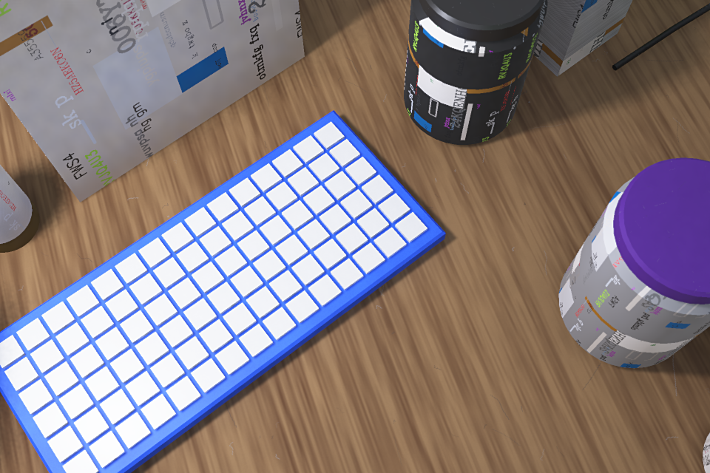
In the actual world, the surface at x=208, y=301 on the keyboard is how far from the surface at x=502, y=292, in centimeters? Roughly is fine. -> 20 cm
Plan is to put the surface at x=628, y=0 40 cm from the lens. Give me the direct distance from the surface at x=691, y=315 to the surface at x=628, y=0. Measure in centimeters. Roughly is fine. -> 28 cm
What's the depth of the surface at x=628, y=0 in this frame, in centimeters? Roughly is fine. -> 60 cm
